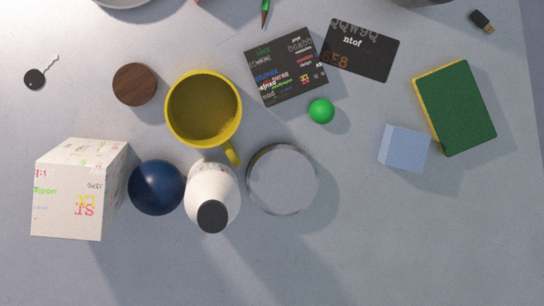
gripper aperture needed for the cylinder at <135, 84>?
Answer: 5.2 centimeters
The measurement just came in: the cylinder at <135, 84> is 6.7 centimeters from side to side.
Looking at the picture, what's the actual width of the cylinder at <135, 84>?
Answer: 6.7 centimeters
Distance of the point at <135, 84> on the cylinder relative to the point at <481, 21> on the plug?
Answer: 53.2 centimeters
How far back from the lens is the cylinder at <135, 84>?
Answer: 137.2 centimeters
